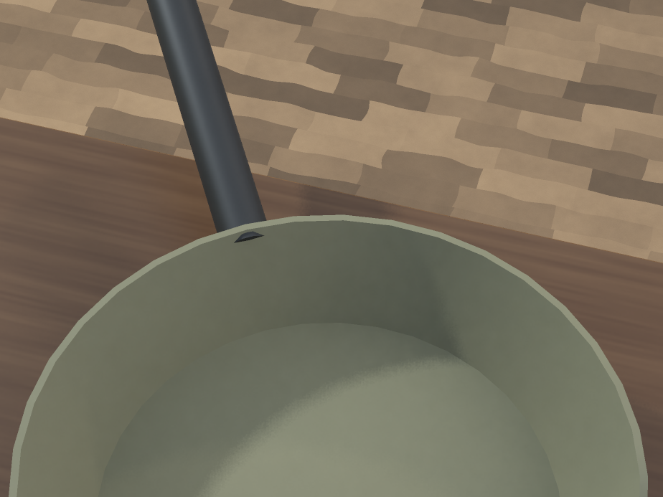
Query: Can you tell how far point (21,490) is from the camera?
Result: 61.3 cm.
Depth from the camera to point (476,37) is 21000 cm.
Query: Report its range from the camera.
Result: About 185.5 cm, going by the photo. Is 21000 cm a typo?
